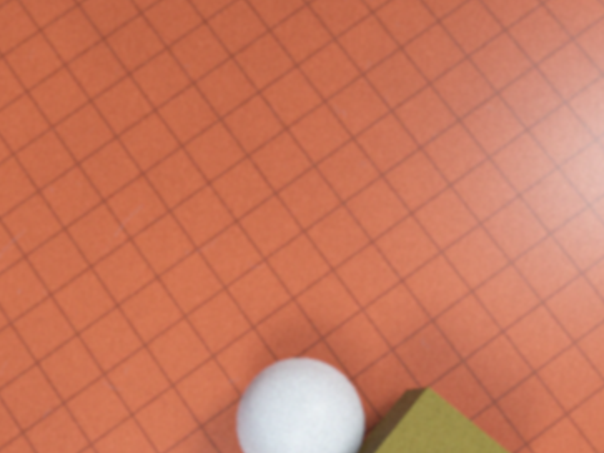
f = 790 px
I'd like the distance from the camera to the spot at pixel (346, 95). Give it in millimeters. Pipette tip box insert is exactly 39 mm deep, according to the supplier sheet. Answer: 290 mm.
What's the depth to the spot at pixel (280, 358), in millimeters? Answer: 269 mm.
